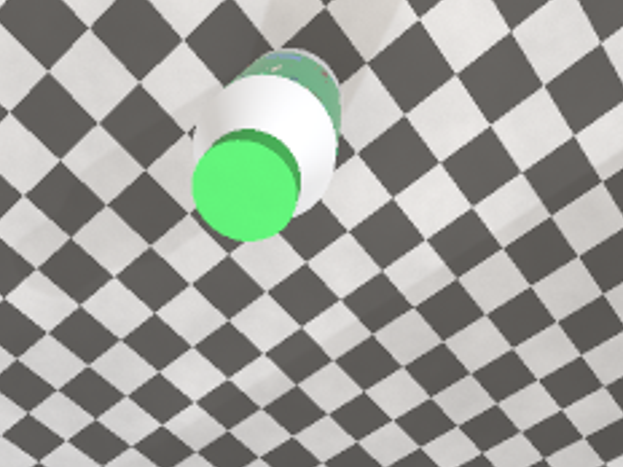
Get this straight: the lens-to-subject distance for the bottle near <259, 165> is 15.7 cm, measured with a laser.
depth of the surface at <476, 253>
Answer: 28.6 cm from the camera.
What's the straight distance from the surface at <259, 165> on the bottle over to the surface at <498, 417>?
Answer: Straight line: 23.8 cm.
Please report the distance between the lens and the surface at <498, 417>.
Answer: The depth is 32.3 cm.
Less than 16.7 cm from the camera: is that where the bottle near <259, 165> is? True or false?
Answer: True.
